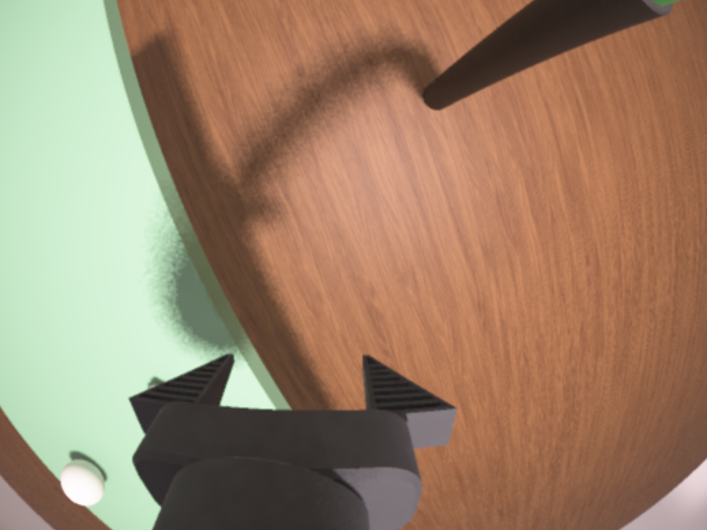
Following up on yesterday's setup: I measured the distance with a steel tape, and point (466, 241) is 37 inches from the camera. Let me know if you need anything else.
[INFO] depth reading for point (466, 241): 37 inches
